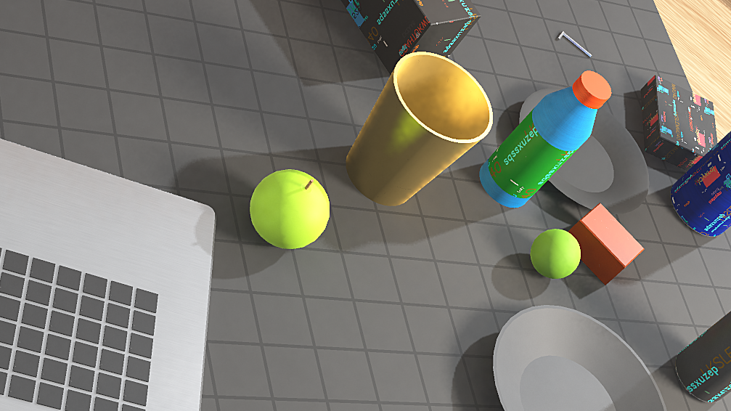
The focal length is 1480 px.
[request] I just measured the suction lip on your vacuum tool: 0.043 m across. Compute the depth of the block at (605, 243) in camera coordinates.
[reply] About 1.29 m
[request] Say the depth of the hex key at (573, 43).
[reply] About 1.497 m
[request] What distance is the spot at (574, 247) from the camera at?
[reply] About 1.251 m
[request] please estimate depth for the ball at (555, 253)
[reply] About 1.245 m
